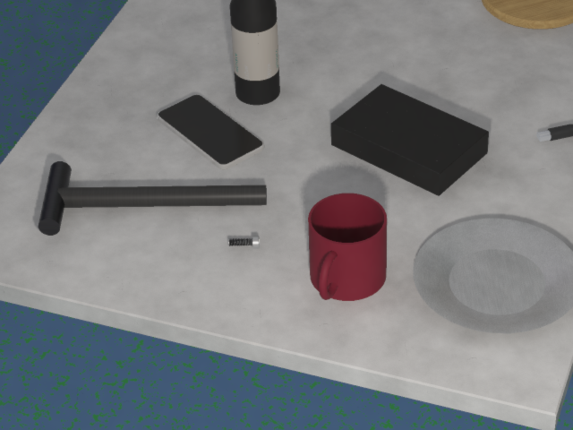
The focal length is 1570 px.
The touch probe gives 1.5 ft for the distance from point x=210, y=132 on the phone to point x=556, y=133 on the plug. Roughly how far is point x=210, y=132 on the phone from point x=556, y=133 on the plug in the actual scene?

Going straight from point x=210, y=132 on the phone to point x=556, y=133 on the plug covers 1.5 ft.

